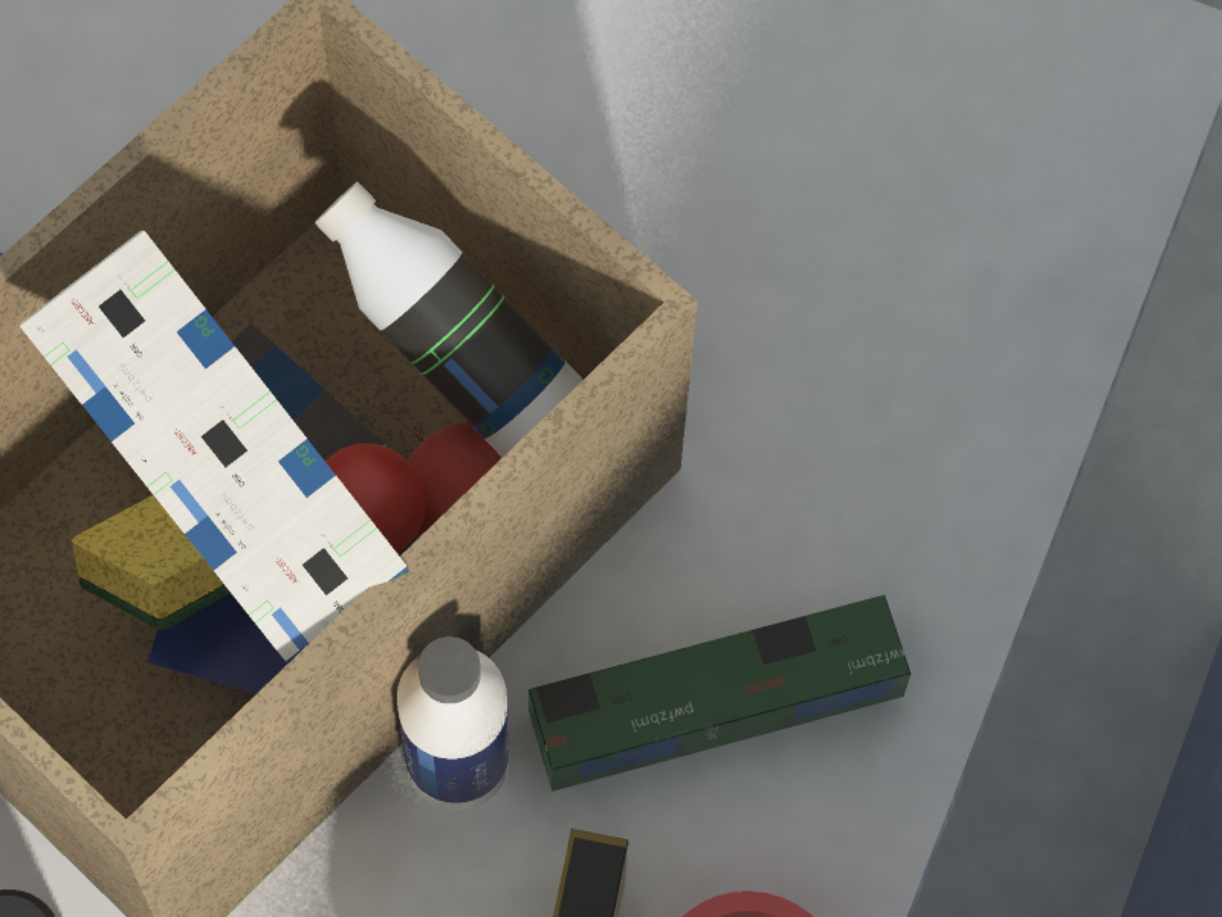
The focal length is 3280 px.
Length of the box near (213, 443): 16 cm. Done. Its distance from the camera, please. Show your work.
Physical size = 16.0 cm (your figure)
Edge pixels: (81, 277), (342, 610)
Size in pixels = √((342 − 81)² + (610 − 277)²) = 423 px
Depth = focal length × physical size ÷ size in pixels = 3280 × 16.0 ÷ 423 = 124.1 cm
